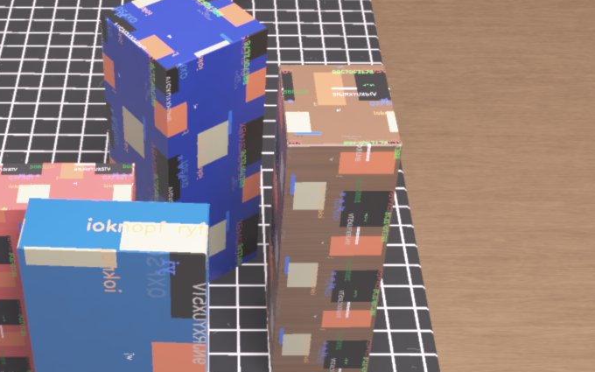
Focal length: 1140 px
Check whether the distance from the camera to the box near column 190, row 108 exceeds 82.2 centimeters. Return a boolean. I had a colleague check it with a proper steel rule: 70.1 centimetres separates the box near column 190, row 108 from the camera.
False

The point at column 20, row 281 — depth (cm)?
That's 65.6 centimeters.

